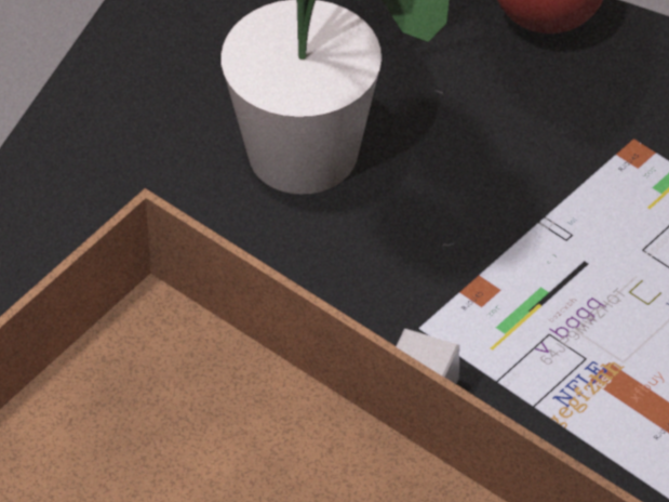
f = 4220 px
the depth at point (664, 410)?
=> About 2.57 m
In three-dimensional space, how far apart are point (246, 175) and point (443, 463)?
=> About 0.26 m
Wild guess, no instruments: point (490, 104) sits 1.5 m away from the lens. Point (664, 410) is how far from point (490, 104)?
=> About 0.27 m
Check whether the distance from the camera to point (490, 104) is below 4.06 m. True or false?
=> True
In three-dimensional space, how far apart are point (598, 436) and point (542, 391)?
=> About 0.05 m
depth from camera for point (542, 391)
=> About 2.59 m
